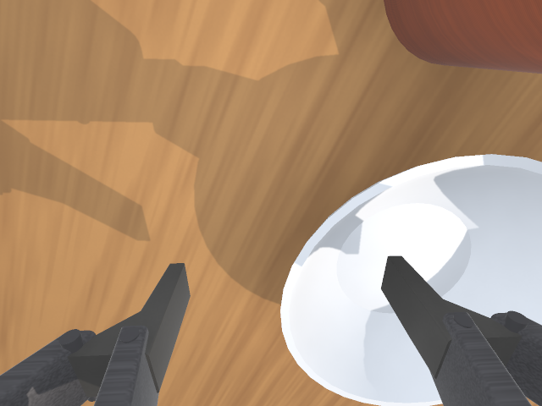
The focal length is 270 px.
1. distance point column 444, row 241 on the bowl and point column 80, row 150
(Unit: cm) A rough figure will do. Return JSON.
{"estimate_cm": 15}
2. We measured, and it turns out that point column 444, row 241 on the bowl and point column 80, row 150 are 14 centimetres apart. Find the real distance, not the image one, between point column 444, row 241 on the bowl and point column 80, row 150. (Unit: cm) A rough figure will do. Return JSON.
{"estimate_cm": 14}
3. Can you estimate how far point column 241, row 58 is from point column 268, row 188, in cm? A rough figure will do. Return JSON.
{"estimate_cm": 4}
